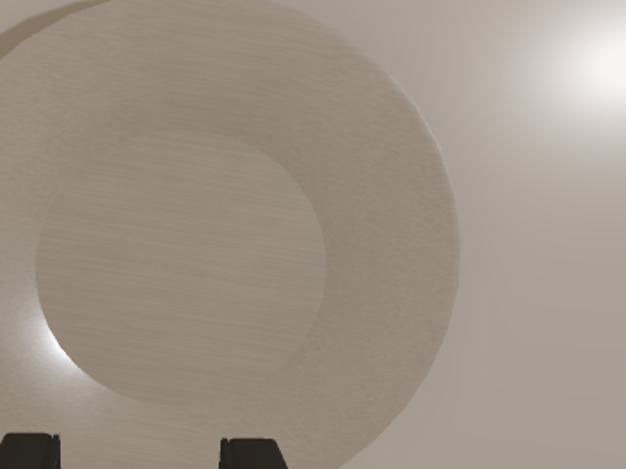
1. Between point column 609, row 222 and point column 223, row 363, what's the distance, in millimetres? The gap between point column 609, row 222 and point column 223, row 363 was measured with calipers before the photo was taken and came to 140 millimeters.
It's 140 millimeters, as stated.
